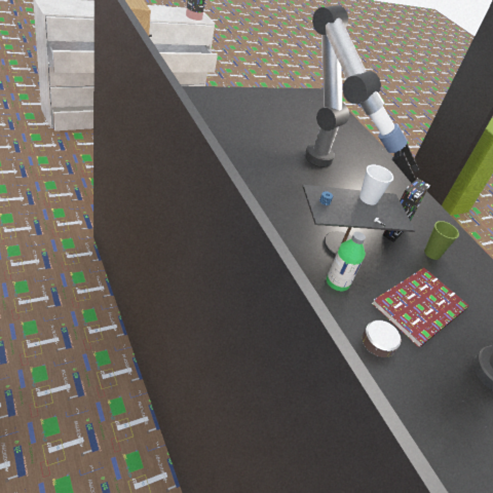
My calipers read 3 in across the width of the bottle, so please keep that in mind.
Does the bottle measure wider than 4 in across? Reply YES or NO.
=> NO
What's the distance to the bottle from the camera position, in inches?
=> 58.8 in
